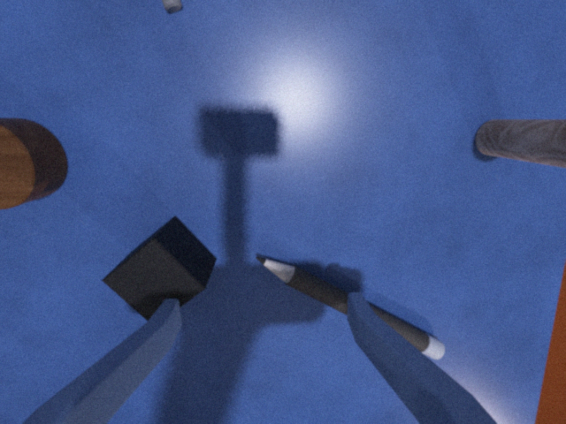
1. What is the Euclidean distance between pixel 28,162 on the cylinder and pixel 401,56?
201 mm
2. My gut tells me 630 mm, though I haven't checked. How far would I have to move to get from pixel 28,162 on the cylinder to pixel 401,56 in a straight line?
201 mm
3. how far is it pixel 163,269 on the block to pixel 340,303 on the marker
110 mm
